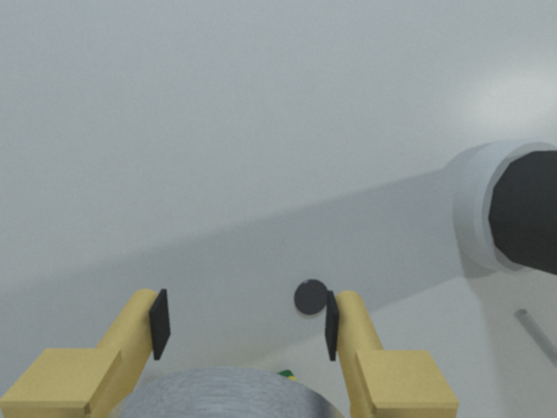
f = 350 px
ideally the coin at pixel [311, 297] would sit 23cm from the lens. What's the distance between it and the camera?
~20.5cm
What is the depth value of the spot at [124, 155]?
~17cm
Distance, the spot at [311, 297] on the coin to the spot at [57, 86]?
~16.7cm
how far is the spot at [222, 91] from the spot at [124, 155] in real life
~5.8cm
